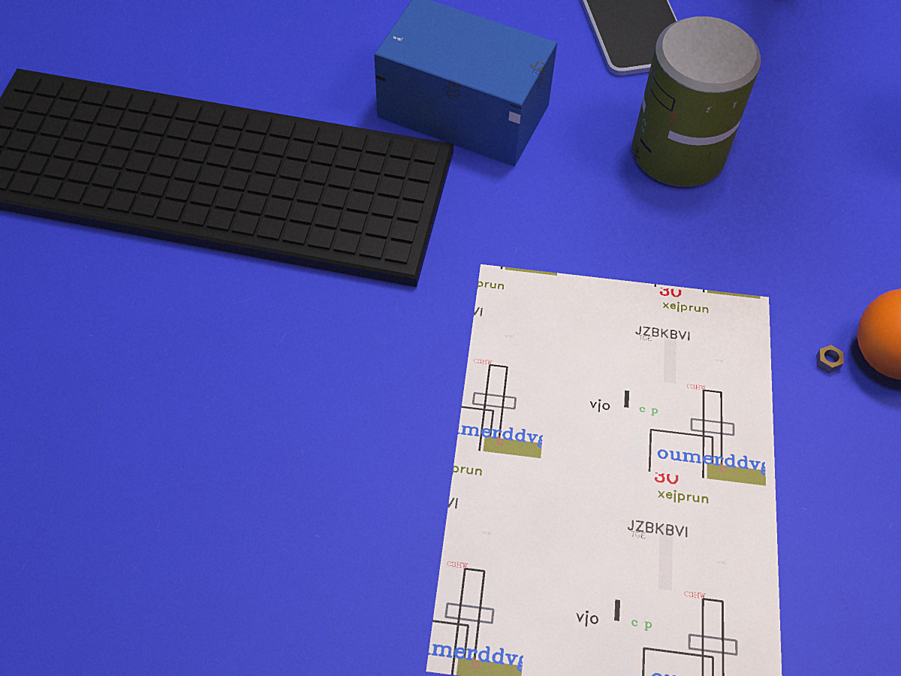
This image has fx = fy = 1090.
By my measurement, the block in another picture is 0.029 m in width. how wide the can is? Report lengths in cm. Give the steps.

Distance from the camera ≈ 78.3 cm
Opposite edges: (646, 84), (740, 118)
Size in the image = √((740 − 646)² + (118 − 84)²) = 100 px
Physical size = distance from the camera × size in the image / focal length = 78.3 × 100 / 1090 = 7.2 cm
